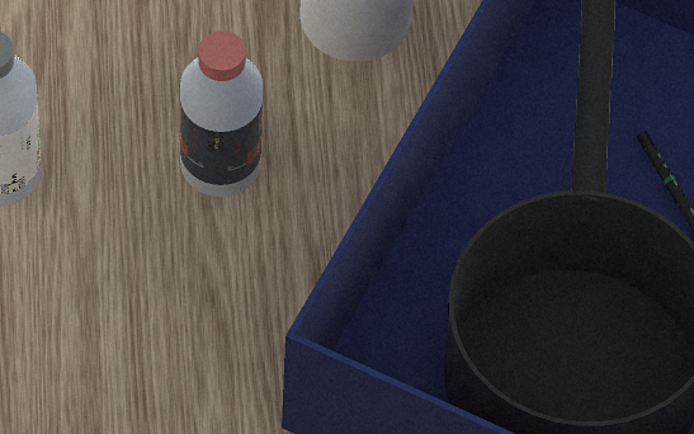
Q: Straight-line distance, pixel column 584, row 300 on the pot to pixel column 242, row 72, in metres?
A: approx. 0.27 metres
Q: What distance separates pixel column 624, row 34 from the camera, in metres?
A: approx. 2.9 metres
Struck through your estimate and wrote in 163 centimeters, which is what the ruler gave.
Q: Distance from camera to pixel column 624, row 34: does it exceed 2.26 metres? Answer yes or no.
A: no
